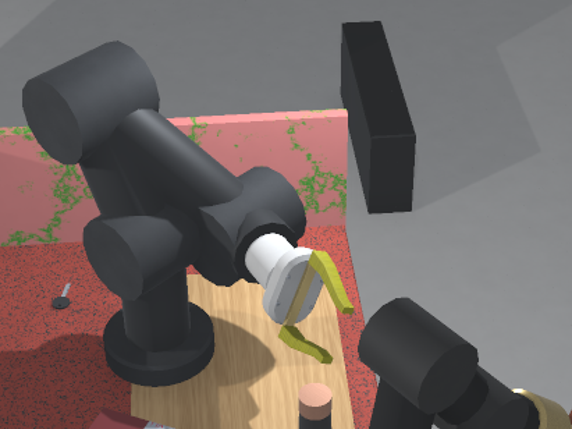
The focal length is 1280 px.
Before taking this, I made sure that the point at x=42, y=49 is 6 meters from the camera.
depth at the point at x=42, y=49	6 meters
